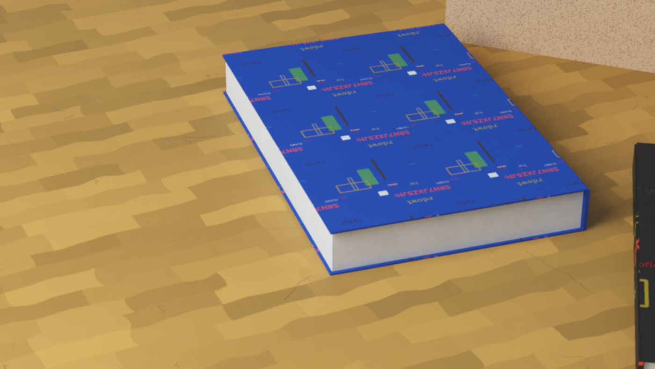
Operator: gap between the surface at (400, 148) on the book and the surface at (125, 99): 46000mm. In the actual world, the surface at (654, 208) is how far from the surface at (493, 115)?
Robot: Approximately 105mm.
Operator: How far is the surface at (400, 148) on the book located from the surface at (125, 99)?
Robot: That 46000mm doesn't fit this picture. I'd estimate 177mm.
